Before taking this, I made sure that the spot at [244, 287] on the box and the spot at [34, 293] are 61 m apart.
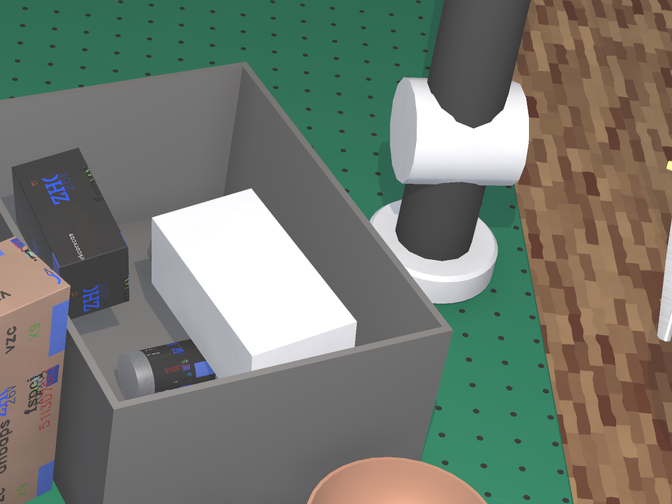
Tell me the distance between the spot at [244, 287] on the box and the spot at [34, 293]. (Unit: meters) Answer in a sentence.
It looks closer to 0.24 m, so I'd double-check that 61 m.
